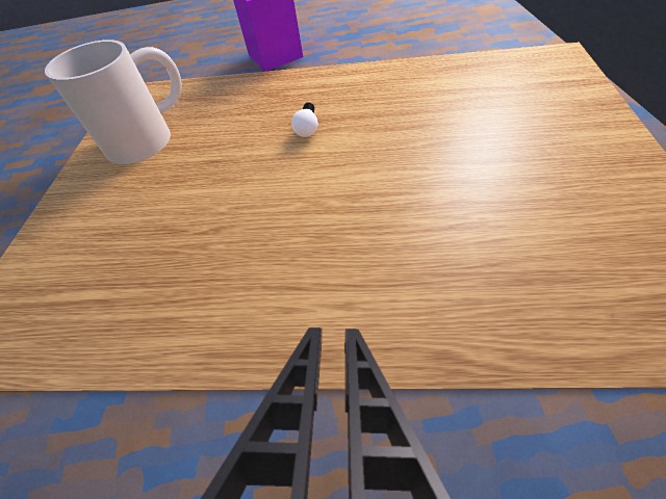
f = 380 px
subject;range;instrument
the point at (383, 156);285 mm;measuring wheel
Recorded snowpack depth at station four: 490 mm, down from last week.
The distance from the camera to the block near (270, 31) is 360 mm.
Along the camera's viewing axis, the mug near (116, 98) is 275 mm out.
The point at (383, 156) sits 285 mm from the camera.
